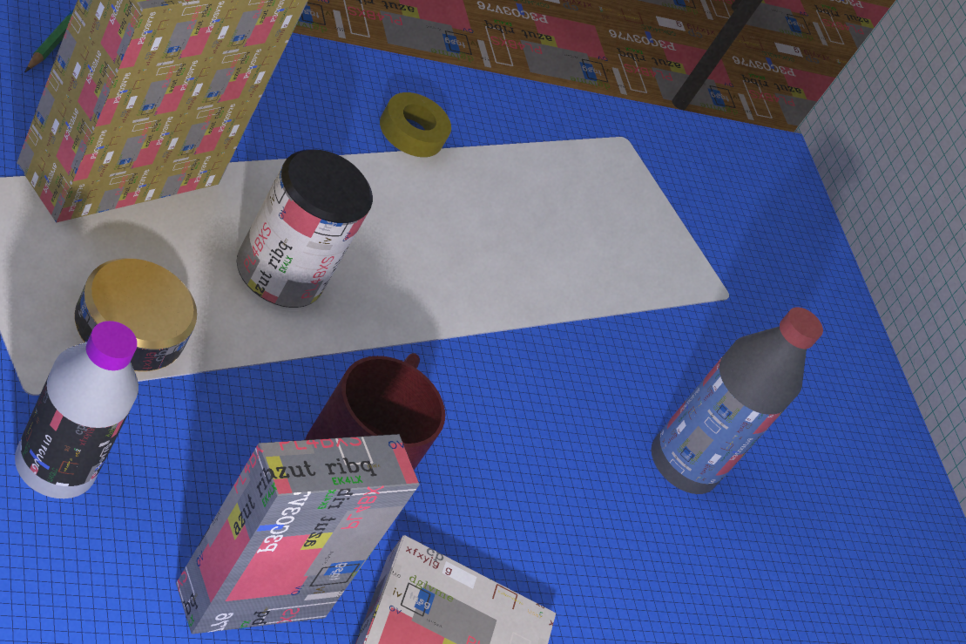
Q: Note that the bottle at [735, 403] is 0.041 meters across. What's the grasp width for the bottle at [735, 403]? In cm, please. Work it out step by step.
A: True span = 4.1 cm (your figure)
Answer: 4.1 cm
